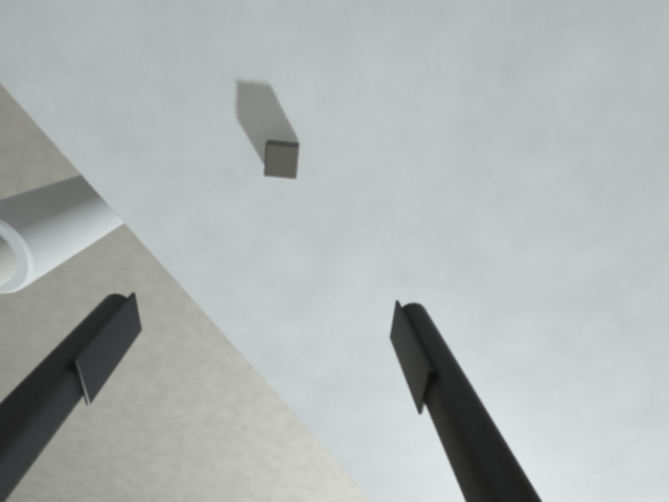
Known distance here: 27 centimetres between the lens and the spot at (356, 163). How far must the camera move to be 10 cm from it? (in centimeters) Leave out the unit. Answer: 17
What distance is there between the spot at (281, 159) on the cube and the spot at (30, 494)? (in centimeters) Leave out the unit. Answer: 218.4
